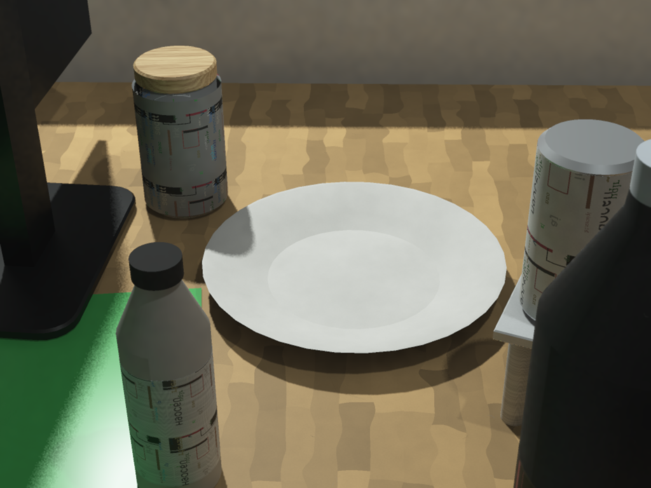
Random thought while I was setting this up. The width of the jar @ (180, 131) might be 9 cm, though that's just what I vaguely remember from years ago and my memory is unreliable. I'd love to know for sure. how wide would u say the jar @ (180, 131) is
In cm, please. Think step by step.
Depth ≈ 92.2 cm
Opposite edges: (138, 136), (223, 127)
Size in pixels = √((223 - 138)² + (136 - 127)²) = 85 px
Focal length ≈ 1070 px
Real size = depth × size in pixels / focal length = 92.2 × 85 / 1070 = 7.3 cm
